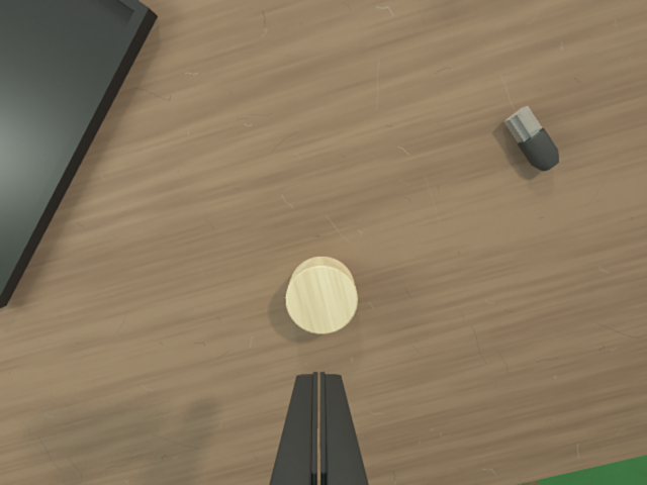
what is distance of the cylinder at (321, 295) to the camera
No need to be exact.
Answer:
20 centimetres
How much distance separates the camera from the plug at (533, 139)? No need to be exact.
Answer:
19 centimetres
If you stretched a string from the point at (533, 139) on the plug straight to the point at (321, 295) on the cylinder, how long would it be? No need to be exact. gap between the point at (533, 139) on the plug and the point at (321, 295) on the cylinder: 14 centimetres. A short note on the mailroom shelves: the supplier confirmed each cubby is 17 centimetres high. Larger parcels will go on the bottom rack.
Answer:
14 centimetres
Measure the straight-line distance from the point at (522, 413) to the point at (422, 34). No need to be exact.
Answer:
24 centimetres
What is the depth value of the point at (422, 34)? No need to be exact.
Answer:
19 centimetres
